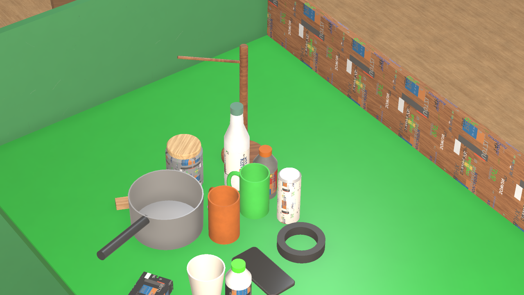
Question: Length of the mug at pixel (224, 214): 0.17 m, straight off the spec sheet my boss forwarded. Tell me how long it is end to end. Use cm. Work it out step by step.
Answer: True size = 17.0 cm (as stated)
So the length is 17.0 cm.
